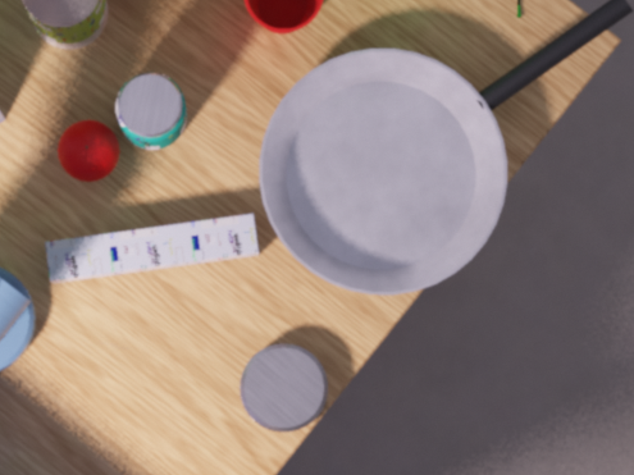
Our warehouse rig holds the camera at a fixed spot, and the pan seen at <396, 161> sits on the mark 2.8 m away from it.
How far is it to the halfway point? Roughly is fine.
1.4 m
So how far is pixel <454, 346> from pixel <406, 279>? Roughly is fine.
0.7 m
